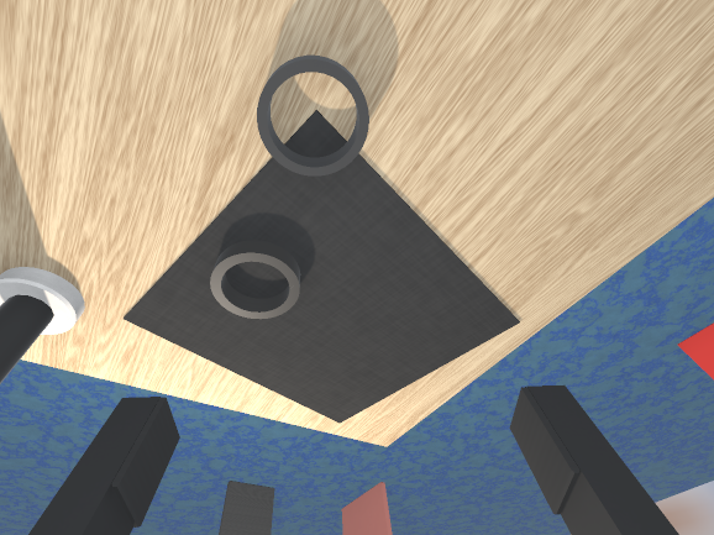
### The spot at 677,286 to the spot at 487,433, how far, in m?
1.352

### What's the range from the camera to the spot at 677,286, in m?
1.619

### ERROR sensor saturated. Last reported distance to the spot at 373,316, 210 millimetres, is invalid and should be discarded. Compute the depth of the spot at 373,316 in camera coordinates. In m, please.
0.471

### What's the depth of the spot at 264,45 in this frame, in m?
0.273

